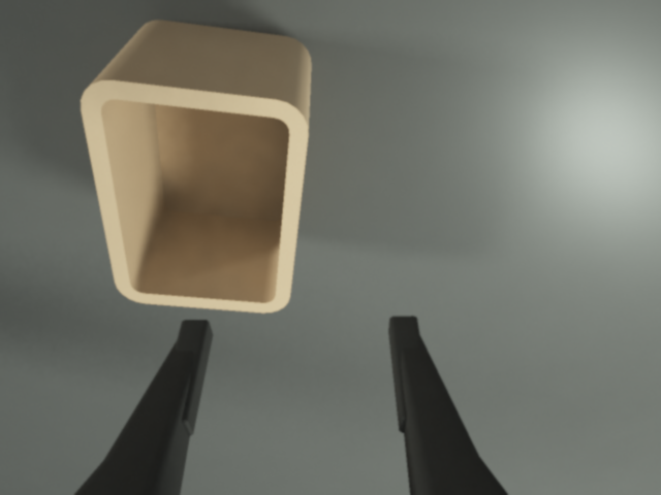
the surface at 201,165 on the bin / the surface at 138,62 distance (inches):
2.9
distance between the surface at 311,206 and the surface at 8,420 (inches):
11.6
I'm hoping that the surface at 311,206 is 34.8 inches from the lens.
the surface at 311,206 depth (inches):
9.9
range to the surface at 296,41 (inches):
7.8
